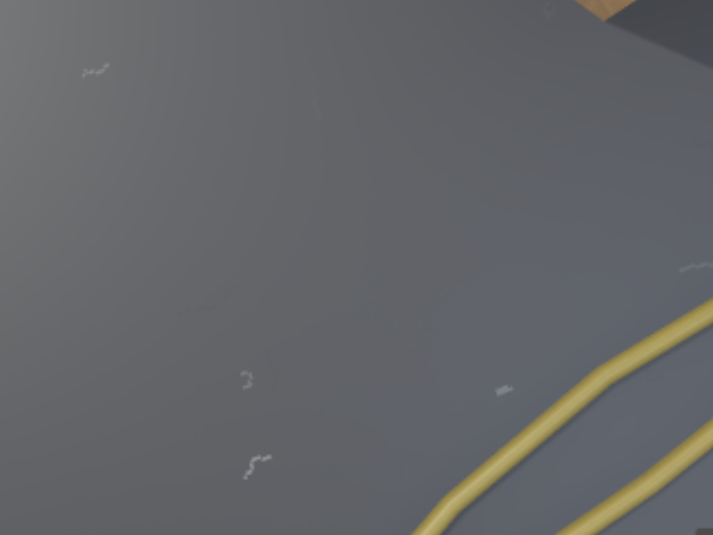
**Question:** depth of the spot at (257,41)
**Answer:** 19.5 cm

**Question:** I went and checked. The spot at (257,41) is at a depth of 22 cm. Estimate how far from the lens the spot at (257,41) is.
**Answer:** 22 cm

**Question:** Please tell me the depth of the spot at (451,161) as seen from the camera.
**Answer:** 22.3 cm

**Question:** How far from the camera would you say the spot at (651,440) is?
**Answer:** 22.7 cm

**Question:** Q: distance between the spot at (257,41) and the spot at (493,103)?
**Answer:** 4.7 cm

